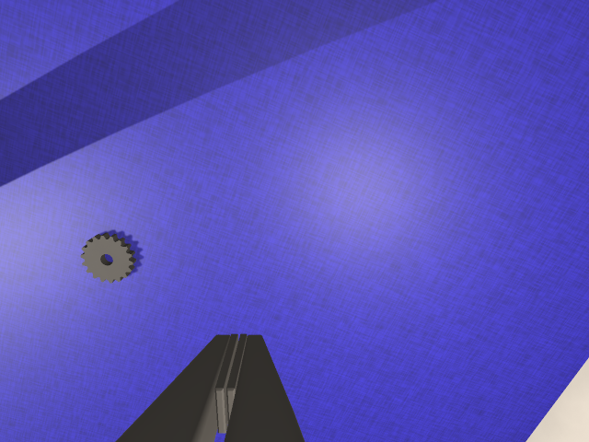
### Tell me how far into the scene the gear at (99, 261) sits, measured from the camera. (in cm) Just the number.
38.7

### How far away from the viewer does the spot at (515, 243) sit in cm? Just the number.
39.5

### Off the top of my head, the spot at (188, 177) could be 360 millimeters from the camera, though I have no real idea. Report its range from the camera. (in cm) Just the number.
37.1

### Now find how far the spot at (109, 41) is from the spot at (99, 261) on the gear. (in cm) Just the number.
21.4

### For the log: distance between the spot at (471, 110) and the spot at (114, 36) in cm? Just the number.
33.8

